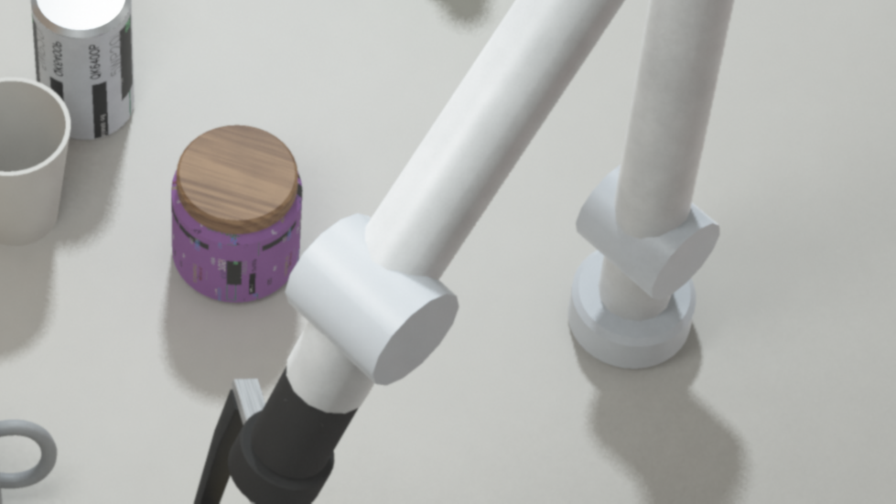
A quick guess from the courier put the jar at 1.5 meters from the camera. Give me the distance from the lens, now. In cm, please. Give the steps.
Actual span ≈ 8.4 cm
Opposite edges: (171, 214), (301, 214)
Span in the image = 301 - 171 = 130 px
Focal length ≈ 3110 px
Distance from the camera = focal length * actual span / span in the image = 3110 * 8.4 / 130 = 201.0 cm
